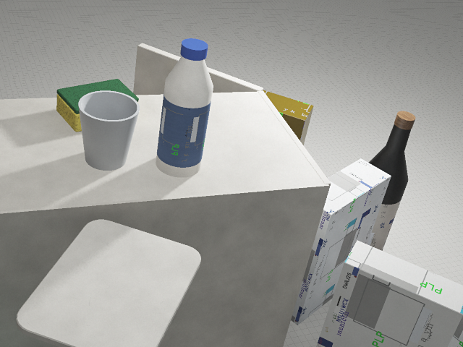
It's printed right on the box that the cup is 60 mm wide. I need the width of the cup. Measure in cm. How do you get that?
True span ~ 6.0 cm, as given
So the width is 6.0 cm.
